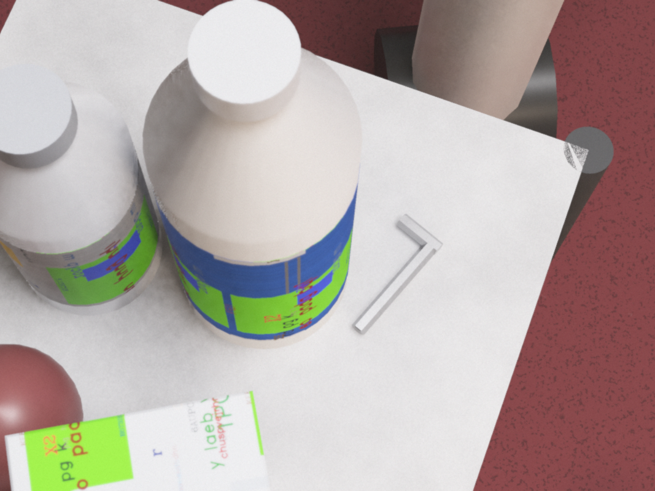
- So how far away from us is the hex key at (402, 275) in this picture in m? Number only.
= 0.57
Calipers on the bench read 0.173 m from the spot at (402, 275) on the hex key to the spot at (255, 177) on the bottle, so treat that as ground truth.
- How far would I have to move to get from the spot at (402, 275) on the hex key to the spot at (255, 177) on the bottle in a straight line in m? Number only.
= 0.173
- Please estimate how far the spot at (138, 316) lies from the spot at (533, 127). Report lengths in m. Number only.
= 0.45
